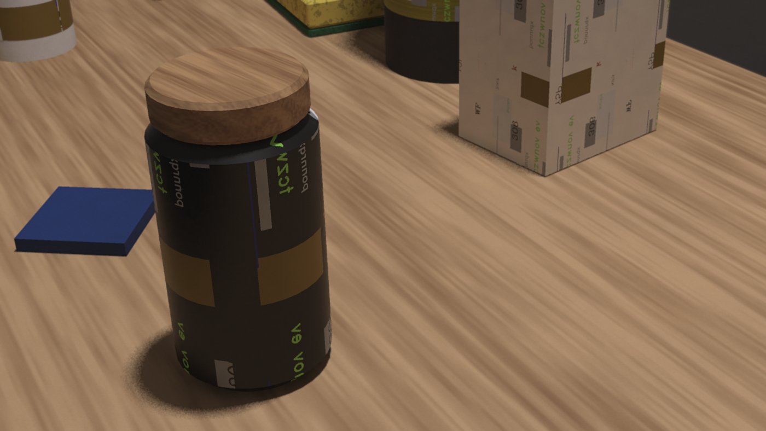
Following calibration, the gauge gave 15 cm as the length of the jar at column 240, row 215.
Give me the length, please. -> Based on your figure, 15 cm.
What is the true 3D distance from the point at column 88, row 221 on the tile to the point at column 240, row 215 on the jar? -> 20.8 cm
